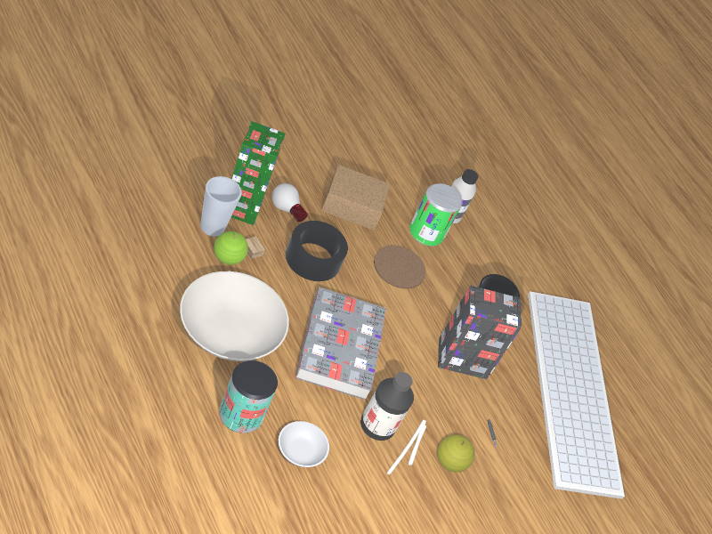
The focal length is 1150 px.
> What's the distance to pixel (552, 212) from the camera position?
8ft
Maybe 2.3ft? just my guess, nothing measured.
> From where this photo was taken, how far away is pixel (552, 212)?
8ft
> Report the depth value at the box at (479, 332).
6.6ft
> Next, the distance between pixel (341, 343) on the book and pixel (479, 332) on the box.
0.8ft
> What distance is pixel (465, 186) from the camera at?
7.4ft
